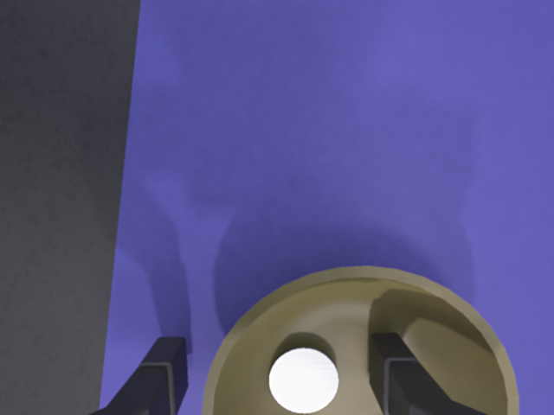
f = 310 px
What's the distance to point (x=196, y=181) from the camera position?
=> Roughly 106 millimeters.
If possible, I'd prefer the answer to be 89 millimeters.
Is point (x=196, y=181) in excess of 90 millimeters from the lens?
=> Yes.
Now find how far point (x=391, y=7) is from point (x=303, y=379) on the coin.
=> Roughly 126 millimeters.
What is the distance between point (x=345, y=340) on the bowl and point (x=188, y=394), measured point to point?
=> Roughly 62 millimeters.
